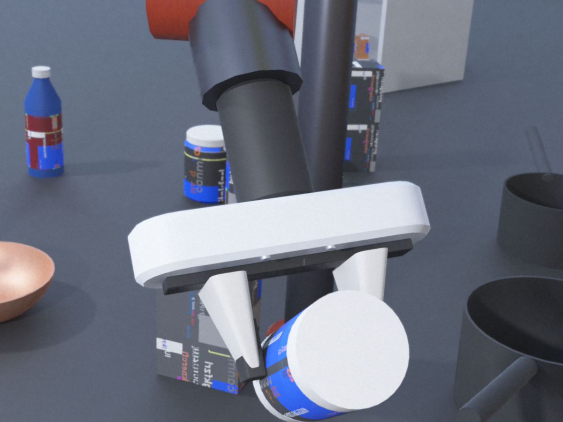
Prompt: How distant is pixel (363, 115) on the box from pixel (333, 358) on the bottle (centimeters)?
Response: It's about 130.6 centimetres.

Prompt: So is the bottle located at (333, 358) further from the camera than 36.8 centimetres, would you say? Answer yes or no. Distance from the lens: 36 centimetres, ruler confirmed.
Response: no

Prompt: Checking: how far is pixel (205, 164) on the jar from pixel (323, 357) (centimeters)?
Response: It comes to 105.5 centimetres.

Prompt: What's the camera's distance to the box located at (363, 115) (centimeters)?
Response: It's 156.4 centimetres away.

